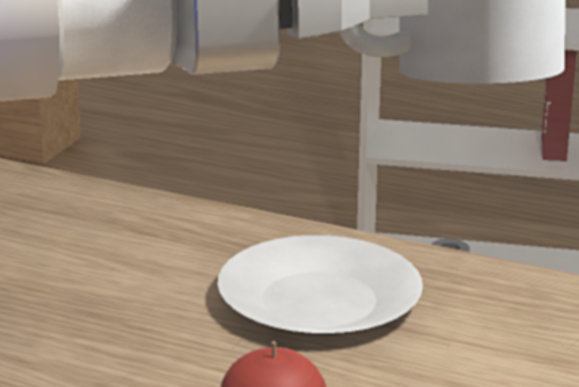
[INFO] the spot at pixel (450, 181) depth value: 293 cm
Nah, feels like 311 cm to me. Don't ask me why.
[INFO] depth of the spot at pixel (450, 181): 293 cm
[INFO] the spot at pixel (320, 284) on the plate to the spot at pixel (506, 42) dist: 48 cm
